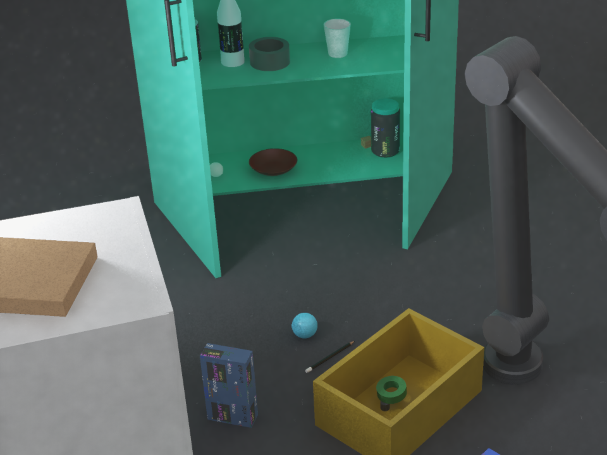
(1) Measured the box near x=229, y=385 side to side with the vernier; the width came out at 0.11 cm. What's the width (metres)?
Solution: About 0.11 metres, going by the photo. Is 0.11 cm a typo?
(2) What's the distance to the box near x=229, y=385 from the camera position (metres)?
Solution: 2.21 metres
